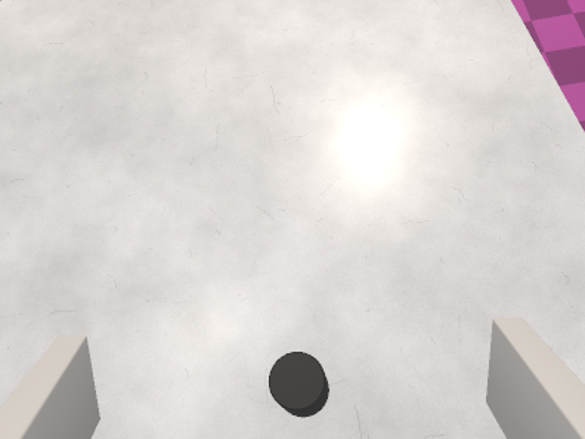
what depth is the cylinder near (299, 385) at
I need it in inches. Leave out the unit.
9
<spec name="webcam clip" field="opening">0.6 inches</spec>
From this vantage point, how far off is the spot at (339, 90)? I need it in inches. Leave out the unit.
12.8
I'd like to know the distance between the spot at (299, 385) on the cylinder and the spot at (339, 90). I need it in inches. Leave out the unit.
6.8
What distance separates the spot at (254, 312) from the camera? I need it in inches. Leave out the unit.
10.8
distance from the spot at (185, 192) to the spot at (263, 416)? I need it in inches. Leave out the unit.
4.9
